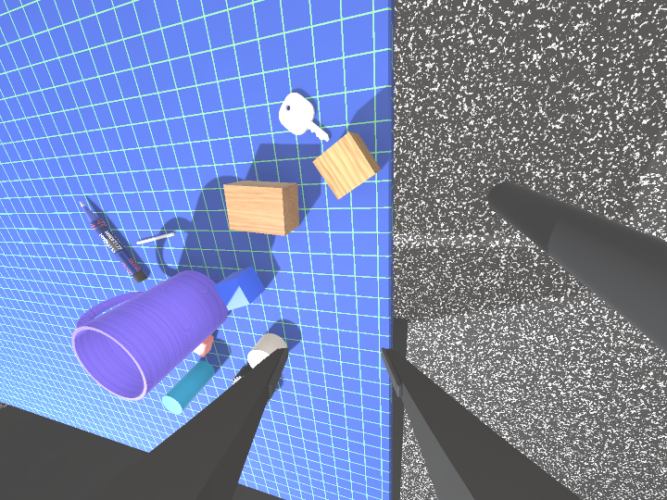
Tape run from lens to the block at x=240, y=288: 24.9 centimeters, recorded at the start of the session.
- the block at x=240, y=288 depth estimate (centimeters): 24.9
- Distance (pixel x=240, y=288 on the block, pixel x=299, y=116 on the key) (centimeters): 16.1
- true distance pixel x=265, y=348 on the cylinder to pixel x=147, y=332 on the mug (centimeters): 10.9
